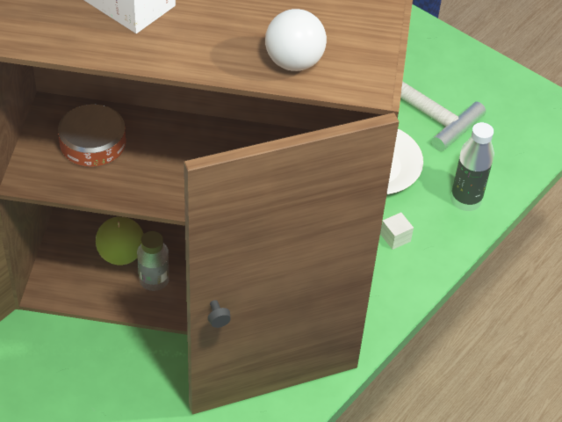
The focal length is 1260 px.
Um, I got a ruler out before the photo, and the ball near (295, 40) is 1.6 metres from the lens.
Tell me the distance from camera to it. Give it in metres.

1.6 metres.

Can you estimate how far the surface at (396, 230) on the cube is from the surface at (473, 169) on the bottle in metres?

0.17 metres.

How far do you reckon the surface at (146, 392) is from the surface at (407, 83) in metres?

0.86 metres.

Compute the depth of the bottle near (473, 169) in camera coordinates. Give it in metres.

2.2 metres.

